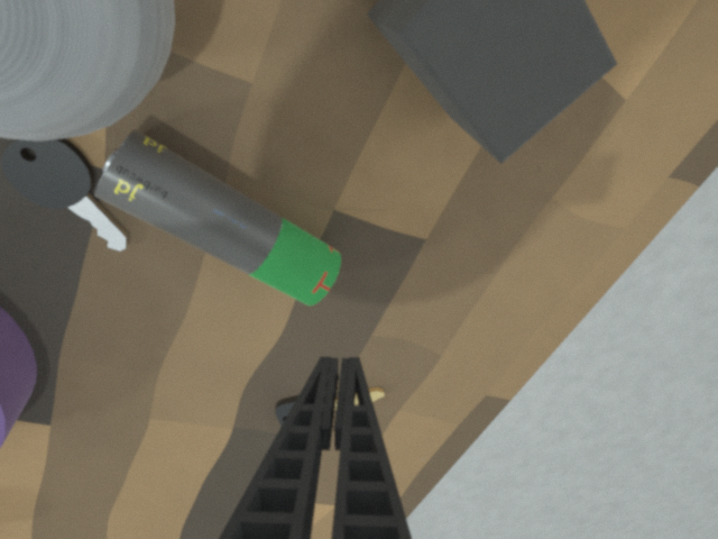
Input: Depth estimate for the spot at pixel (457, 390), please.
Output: About 8.4 in.
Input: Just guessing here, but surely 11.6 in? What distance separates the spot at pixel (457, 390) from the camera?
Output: About 8.4 in.
